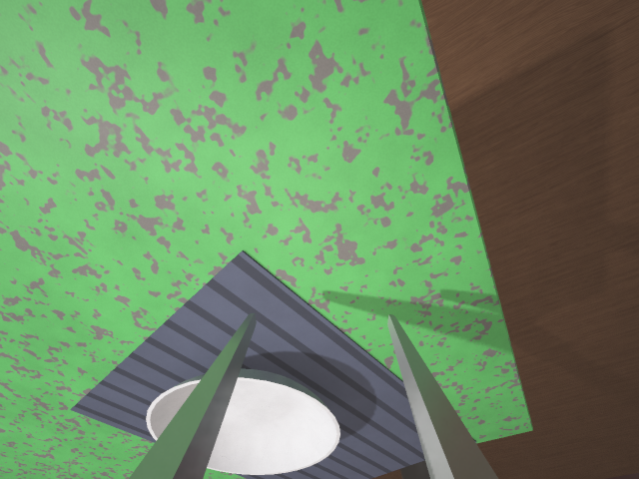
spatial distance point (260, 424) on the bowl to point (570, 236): 166cm
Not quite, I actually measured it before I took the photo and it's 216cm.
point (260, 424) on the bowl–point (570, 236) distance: 216cm
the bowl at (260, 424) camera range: 30cm
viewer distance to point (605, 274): 165cm
